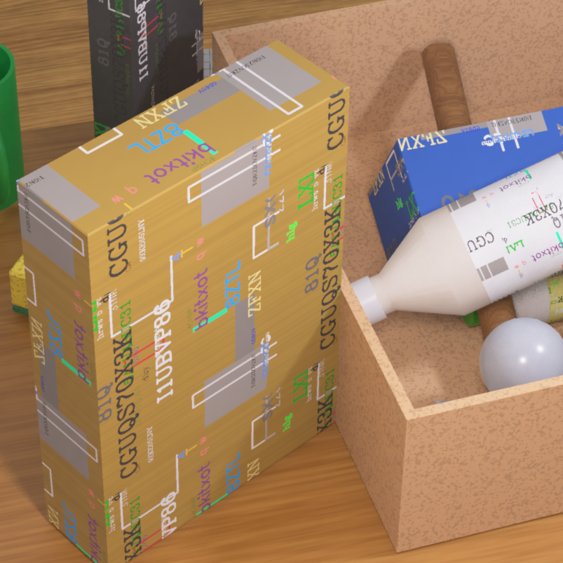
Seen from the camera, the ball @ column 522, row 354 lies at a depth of 134 centimetres.
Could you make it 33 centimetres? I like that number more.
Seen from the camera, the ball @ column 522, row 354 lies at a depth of 134 centimetres.
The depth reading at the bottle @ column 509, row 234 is 135 centimetres.
